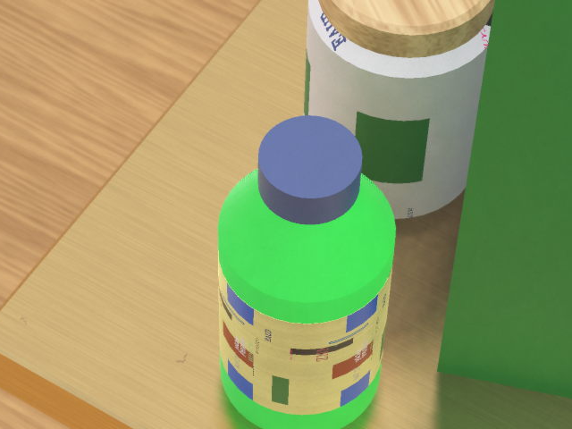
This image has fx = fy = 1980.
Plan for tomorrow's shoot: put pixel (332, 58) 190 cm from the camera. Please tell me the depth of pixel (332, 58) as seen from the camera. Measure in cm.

about 63.9 cm

